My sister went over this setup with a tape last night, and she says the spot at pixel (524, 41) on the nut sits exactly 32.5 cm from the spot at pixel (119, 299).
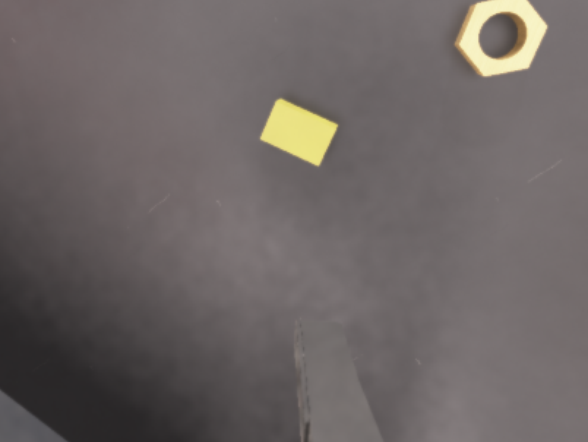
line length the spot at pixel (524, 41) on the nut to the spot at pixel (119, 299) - 32.5 cm
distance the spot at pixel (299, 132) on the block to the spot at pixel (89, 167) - 15.7 cm
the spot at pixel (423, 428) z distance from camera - 42.8 cm
